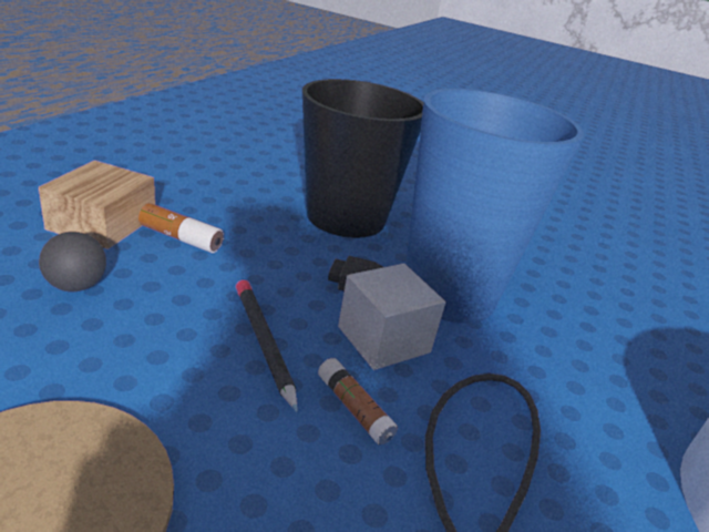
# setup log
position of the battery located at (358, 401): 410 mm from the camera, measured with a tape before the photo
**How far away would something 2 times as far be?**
820 mm

